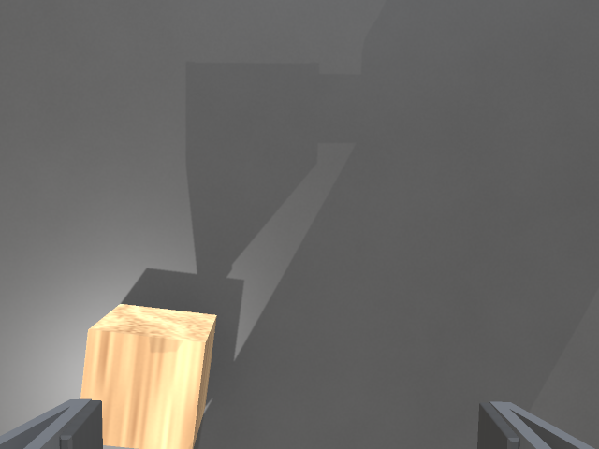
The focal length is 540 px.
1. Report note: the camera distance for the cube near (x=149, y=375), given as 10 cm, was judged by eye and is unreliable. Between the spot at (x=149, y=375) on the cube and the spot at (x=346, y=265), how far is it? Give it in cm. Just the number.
6.4
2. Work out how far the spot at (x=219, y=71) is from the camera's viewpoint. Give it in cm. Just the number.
15.6
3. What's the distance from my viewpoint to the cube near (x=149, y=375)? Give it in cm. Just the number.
13.3
